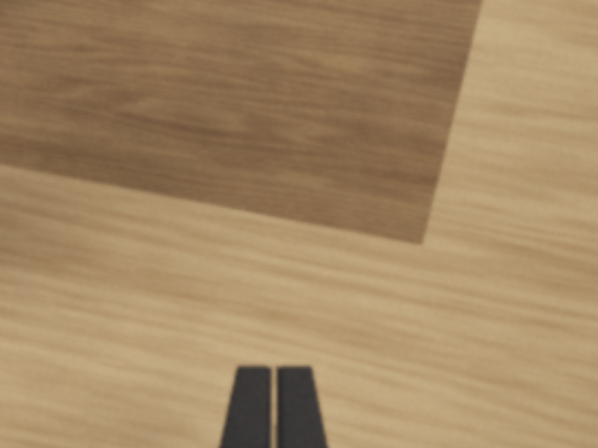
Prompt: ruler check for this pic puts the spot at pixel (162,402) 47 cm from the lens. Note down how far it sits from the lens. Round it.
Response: 47 cm

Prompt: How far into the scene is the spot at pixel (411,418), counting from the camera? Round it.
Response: around 45 cm

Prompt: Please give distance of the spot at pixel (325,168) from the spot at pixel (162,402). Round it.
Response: around 26 cm

